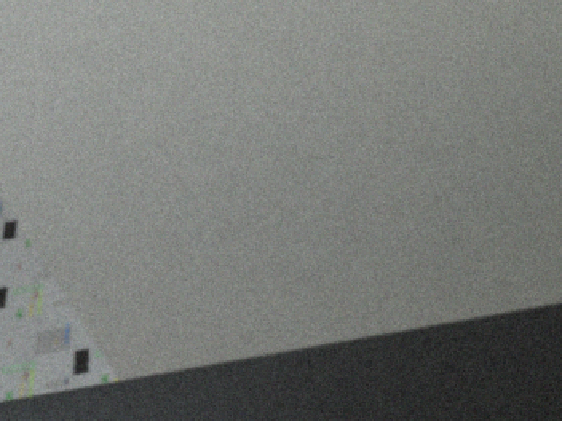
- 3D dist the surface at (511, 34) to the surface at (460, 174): 172 mm.
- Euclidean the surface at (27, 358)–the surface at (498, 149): 1012 mm.
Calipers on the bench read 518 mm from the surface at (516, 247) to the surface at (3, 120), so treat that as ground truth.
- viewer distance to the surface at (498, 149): 626 mm.
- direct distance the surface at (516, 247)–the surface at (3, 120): 518 mm.
